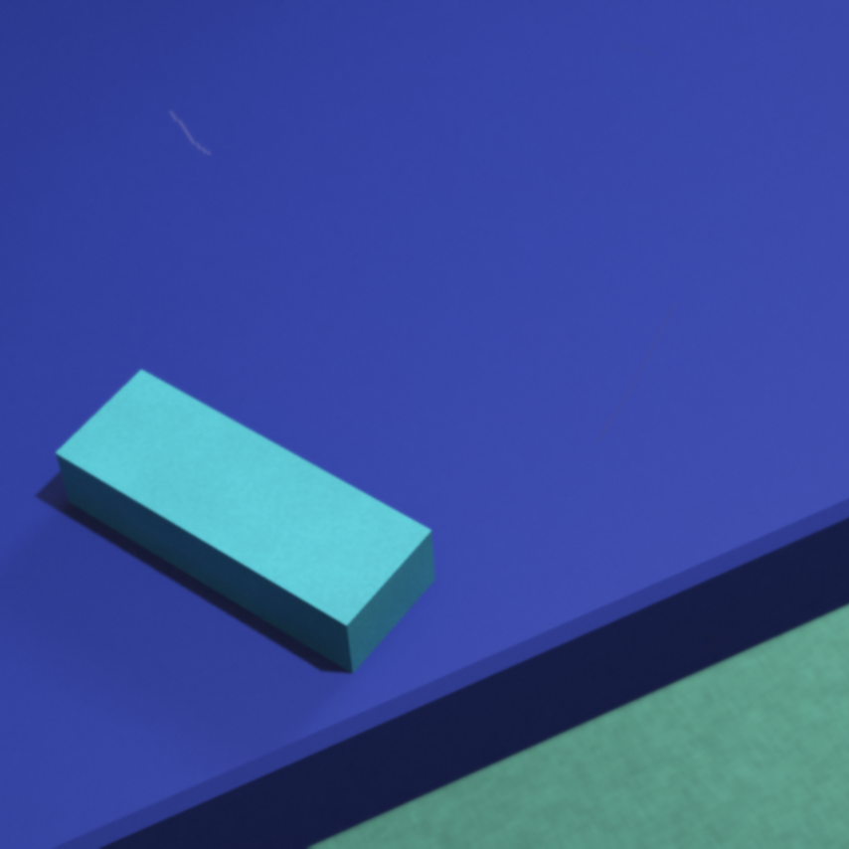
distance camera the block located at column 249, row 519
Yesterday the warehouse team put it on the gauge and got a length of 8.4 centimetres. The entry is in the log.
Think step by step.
Real span ~ 8.4 cm (as stated)
Opposite edges: (91, 419), (406, 610)
Span in the image = sqrt((406 - 91)**2 + (610 - 419)**2) = 368 px
Focal length ~ 2190 px
Depth = focal length * real span / span in the image = 2190 * 8.4 / 368 = 50.0 cm
